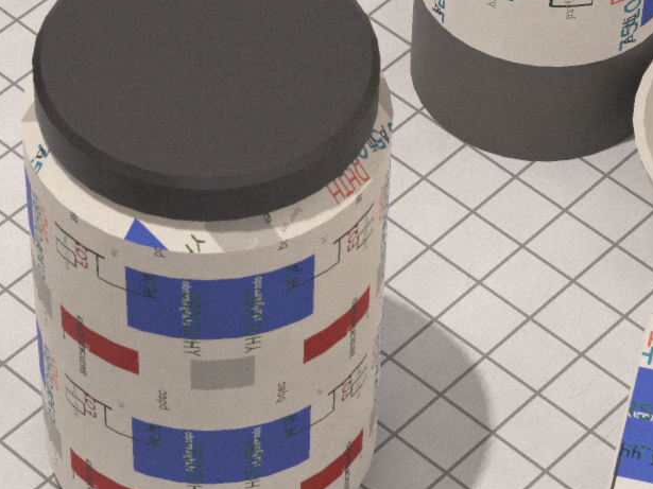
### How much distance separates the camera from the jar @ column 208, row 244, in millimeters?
728 mm

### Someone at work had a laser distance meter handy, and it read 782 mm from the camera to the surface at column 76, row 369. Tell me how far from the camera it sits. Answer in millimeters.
782 mm

